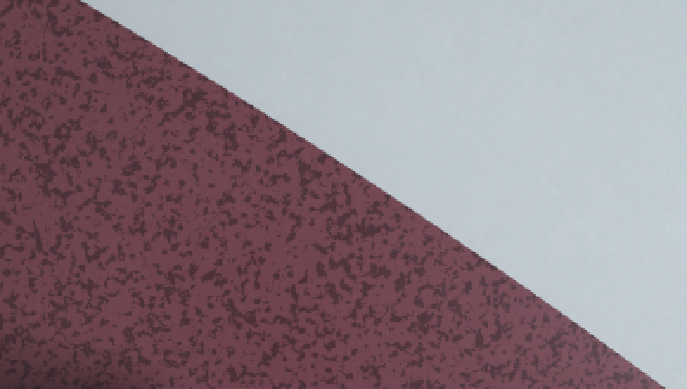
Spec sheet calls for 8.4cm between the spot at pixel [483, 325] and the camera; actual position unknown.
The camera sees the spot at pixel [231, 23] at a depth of 16.4cm.
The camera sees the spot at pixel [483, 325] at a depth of 17.3cm.
